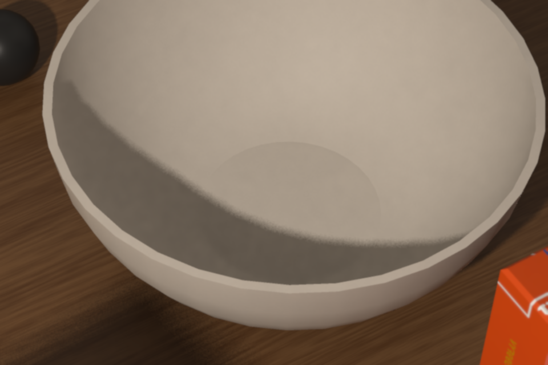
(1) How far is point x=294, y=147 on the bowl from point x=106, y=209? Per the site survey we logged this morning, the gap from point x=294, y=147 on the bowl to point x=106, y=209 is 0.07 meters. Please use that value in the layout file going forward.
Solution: 0.07 meters
